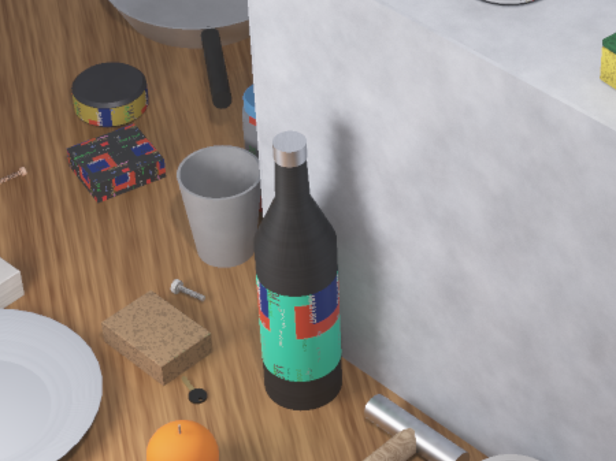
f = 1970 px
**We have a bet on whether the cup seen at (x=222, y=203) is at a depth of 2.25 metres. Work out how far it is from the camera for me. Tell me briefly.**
The camera is 1.98 metres from the cup seen at (x=222, y=203).

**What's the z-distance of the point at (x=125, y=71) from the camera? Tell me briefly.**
That's 2.26 metres.

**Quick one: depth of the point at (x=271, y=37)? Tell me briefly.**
Estimated at 1.76 metres.

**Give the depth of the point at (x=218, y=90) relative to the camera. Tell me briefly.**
That's 2.16 metres.

